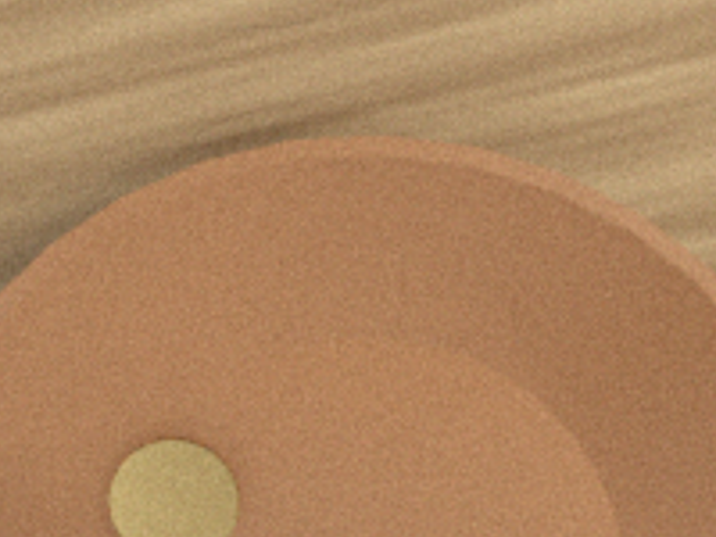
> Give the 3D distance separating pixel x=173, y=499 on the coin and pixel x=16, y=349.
1.5 inches
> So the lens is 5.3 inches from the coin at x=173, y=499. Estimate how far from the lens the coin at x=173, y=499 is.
5.3 inches
